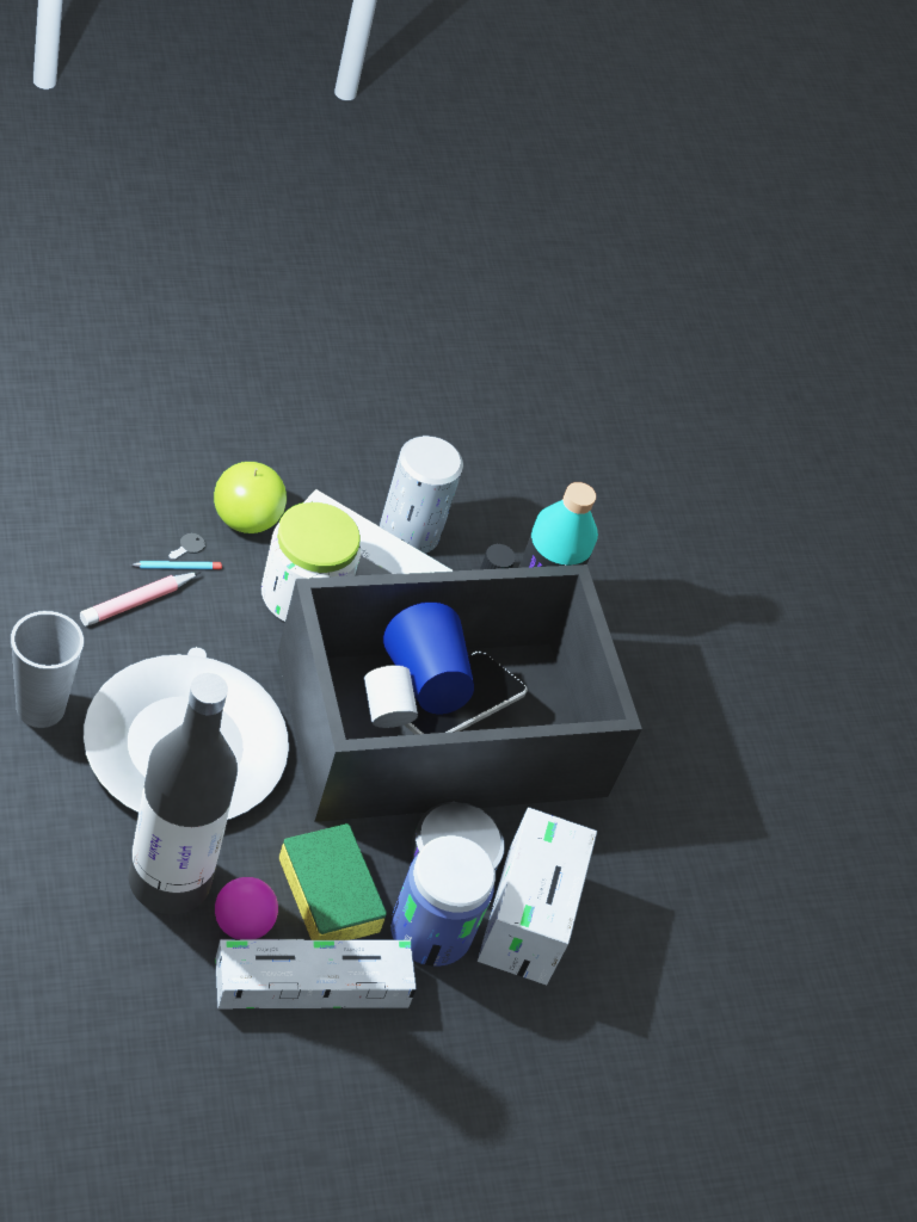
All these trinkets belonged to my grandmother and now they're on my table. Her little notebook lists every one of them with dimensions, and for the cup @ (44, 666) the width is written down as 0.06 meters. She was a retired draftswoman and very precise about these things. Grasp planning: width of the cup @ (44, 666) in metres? 0.06 meters
